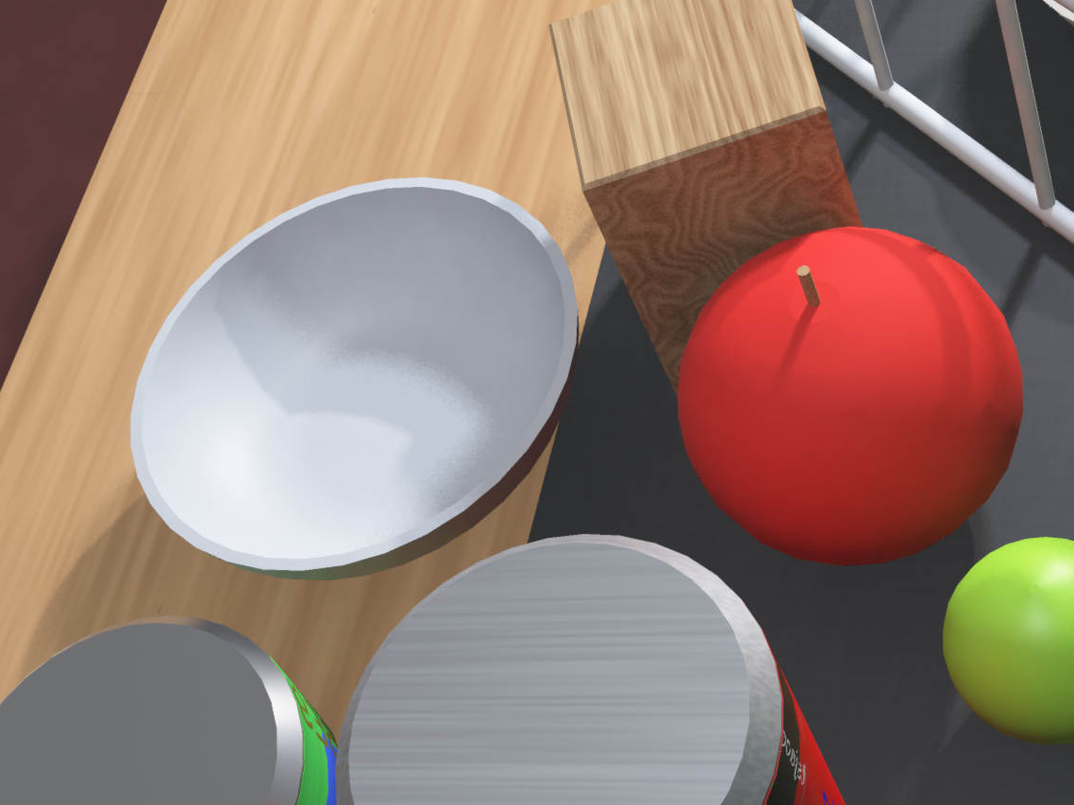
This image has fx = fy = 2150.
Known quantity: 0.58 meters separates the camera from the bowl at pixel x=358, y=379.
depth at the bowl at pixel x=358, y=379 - 0.58 meters
